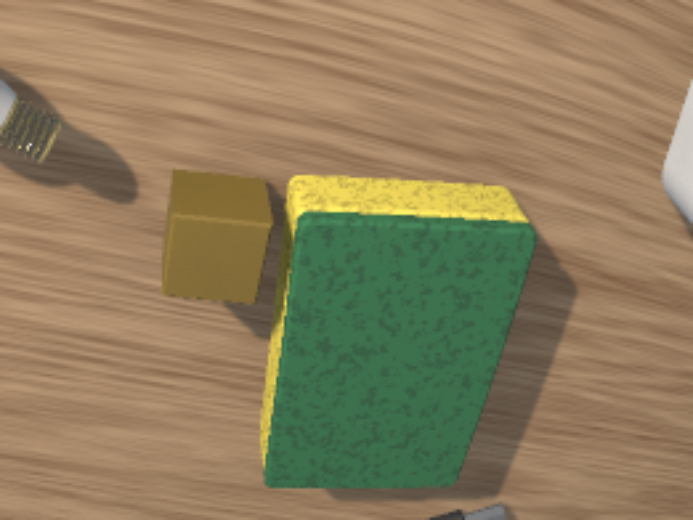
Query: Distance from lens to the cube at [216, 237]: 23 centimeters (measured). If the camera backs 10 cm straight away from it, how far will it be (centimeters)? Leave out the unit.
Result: 33
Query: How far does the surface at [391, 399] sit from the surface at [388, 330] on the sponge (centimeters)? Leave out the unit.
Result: 2.9
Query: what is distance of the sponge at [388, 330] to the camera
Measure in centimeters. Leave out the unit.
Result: 25.7
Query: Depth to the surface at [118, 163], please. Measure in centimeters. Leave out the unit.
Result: 24.2
